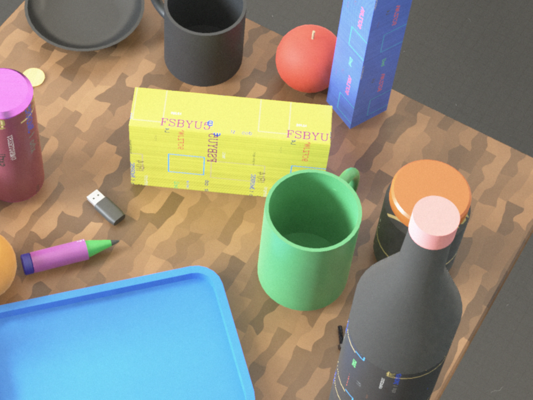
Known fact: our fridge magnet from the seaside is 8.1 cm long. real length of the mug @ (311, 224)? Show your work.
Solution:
Depth ≈ 111.0 cm
Endpoints: (301, 310), (318, 169)
Size in the image = √((318 - 301)² + (310 - 169)²) = 142 px
Focal length ≈ 1320 px
Real size = depth × size in the image / focal length = 111.0 × 142 / 1320 = 11.9 cm
